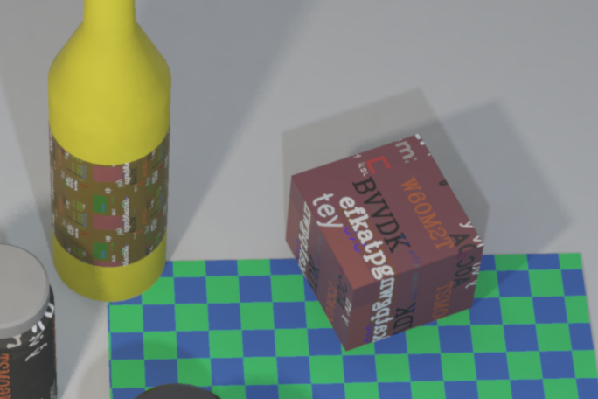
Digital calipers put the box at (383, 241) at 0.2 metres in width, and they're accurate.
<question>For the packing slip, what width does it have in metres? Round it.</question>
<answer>0.2</answer>
